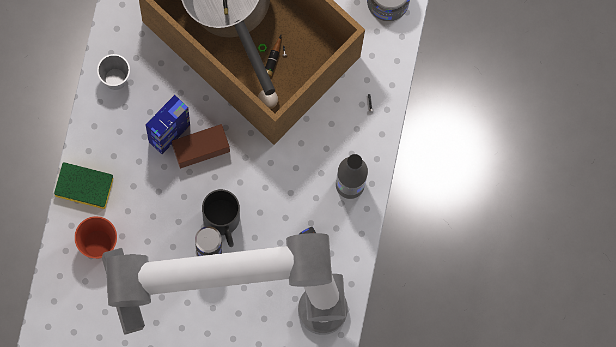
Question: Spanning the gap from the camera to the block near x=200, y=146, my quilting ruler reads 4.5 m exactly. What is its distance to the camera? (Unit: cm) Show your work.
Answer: Distance from the camera ~ 450.0 cm (given)
So the depth is 450.0 cm.
